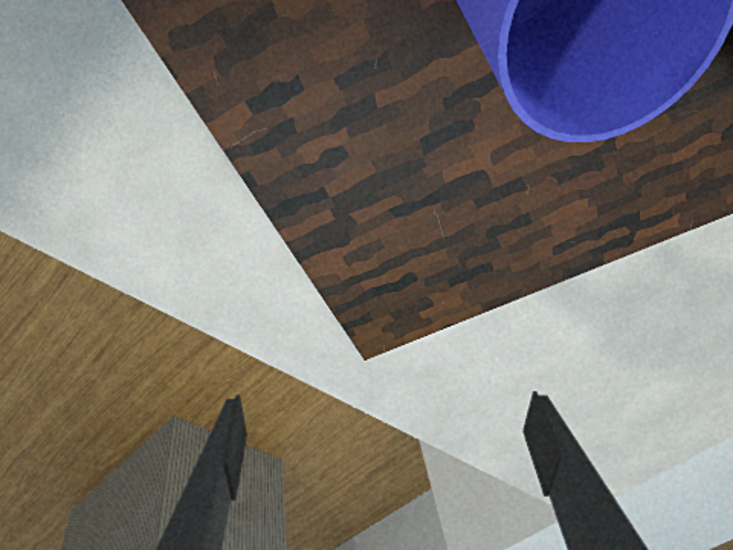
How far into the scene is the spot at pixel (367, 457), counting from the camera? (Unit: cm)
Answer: 205.3 cm
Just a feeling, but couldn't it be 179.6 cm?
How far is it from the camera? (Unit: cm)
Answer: 205.3 cm
